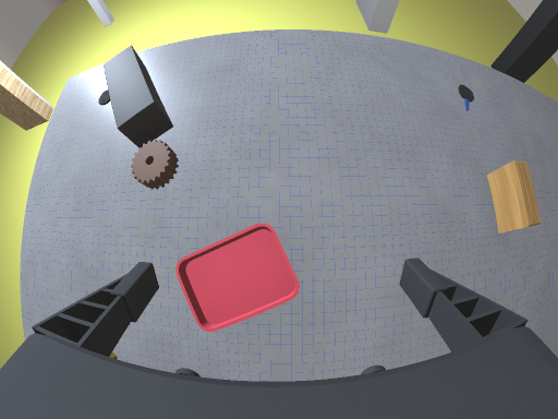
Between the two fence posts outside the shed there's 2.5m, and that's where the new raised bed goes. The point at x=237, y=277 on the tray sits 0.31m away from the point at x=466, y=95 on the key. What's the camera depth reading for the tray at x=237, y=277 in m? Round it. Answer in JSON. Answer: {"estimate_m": 0.17}
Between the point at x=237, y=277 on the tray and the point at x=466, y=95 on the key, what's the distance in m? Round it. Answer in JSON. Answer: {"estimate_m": 0.31}
